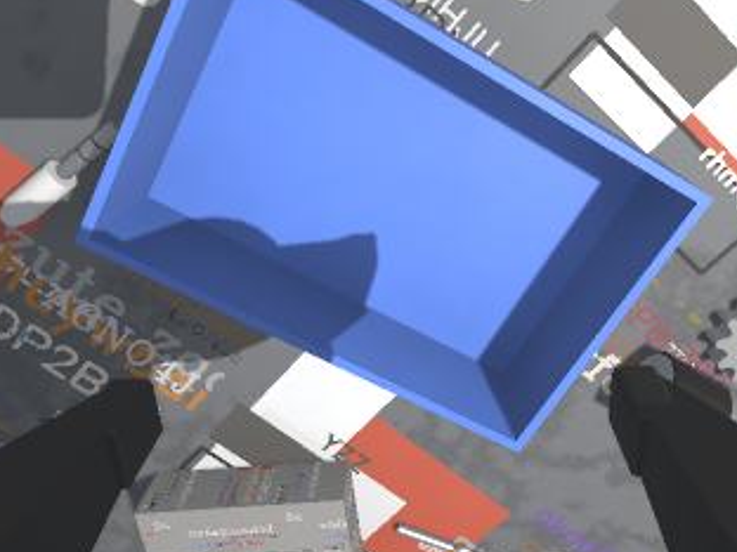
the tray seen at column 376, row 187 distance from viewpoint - 24.3 centimeters
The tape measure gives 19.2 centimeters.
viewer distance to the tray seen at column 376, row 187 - 19.2 centimeters
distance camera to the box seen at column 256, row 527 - 22.7 centimeters
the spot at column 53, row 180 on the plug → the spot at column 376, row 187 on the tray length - 9.4 centimeters
